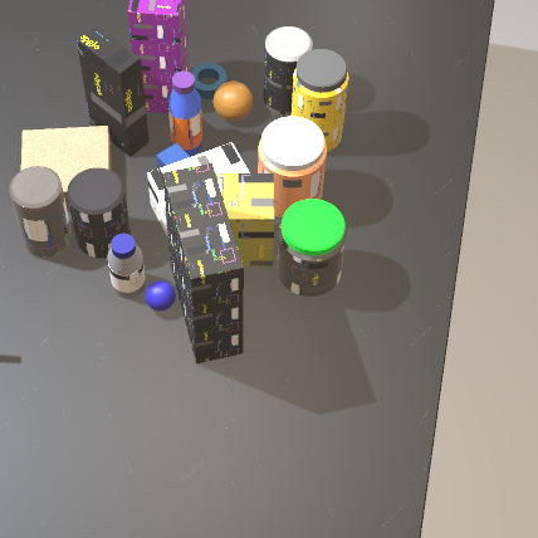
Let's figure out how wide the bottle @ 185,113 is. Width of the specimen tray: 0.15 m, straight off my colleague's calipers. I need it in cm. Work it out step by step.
Depth ≈ 159.7 cm
Edge pixels: (169, 113), (200, 113)
Span in pixels = 200 - 169 = 31 px
Focal length ≈ 1180 px
Actual span = depth * span in pixels / focal length = 159.7 * 31 / 1180 = 4.2 cm
